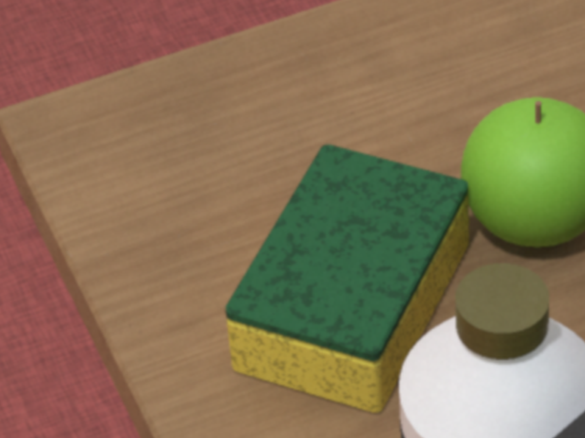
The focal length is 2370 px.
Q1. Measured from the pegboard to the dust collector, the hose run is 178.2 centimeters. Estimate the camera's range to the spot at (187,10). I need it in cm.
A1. 222.7 cm

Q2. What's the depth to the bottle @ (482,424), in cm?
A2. 75.9 cm

